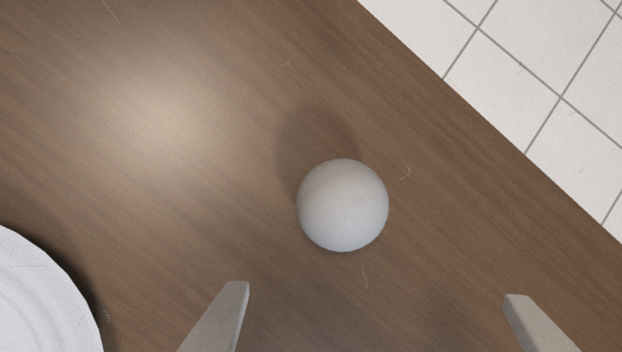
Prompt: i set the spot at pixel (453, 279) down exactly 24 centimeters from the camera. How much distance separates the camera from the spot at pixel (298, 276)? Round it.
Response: 23 centimeters

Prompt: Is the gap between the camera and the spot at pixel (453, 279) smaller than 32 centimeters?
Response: yes

